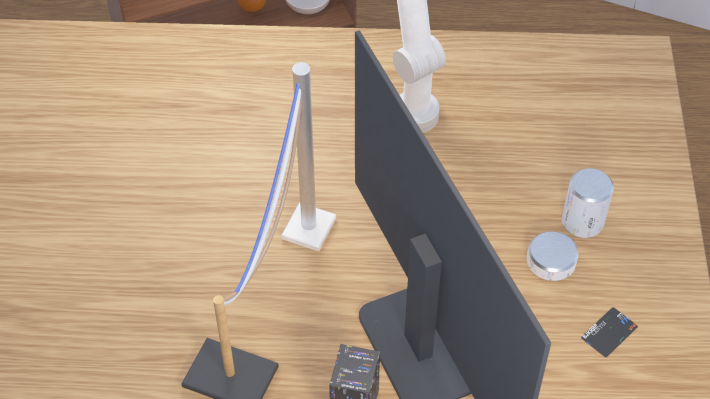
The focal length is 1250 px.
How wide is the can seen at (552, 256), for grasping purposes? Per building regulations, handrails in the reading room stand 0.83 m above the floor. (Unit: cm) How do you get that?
Depth ~ 210.9 cm
Opposite edges: (528, 250), (576, 262)
Apparent span = sqrt((576 - 528)**2 + (262 - 250)**2) = 49 px
Actual span = depth * apparent span / focal length = 210.9 * 49 / 1250 = 8.3 cm
